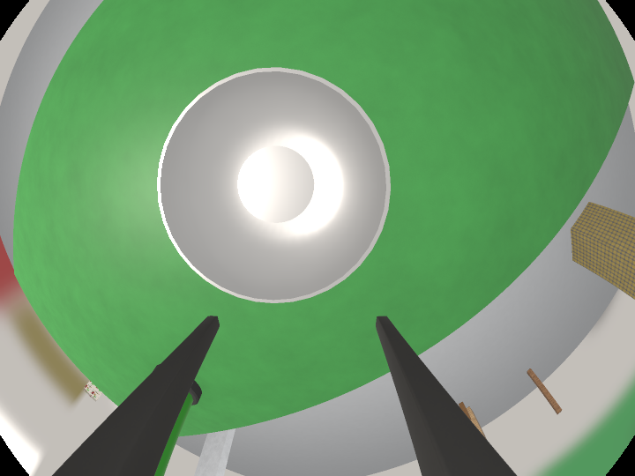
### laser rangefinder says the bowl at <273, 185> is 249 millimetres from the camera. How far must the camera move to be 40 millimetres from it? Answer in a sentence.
It works out to 209 millimetres.

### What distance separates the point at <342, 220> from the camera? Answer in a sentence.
The depth is 243 millimetres.

